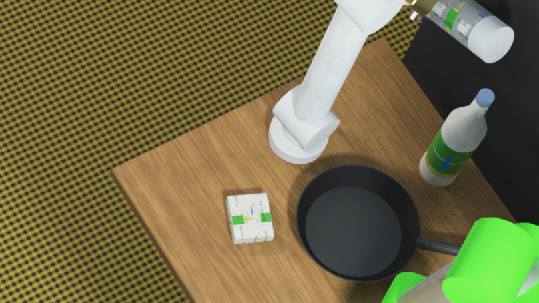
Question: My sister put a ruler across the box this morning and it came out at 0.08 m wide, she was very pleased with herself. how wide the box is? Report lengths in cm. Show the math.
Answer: True span = 8.0 cm (given)
There's nothing to calculate: the width is 8.0 cm.
